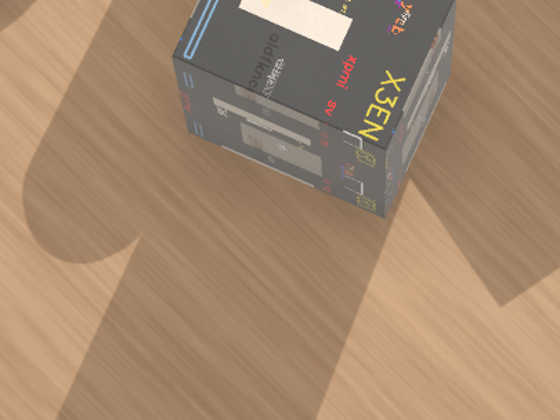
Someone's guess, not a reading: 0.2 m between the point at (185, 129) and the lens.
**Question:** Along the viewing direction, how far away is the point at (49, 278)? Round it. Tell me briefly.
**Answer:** Seen from the camera, the point at (49, 278) lies at a depth of 1.9 m.

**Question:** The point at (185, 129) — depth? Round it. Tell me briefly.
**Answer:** The point at (185, 129) sits 1.9 m from the camera.

